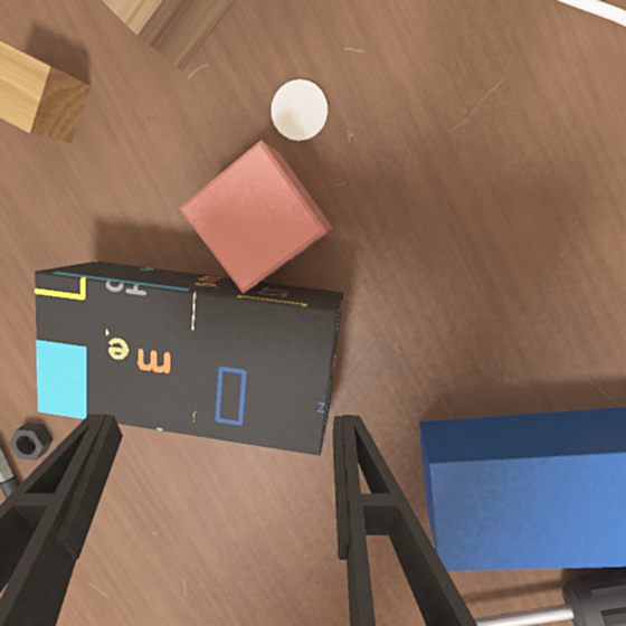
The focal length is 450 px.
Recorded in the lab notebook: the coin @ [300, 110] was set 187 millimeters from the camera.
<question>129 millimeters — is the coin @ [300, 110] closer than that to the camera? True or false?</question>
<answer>False.</answer>
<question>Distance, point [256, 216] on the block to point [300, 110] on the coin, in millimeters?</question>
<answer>Straight line: 57 millimeters.</answer>
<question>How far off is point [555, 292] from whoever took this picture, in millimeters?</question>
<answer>That's 192 millimeters.</answer>
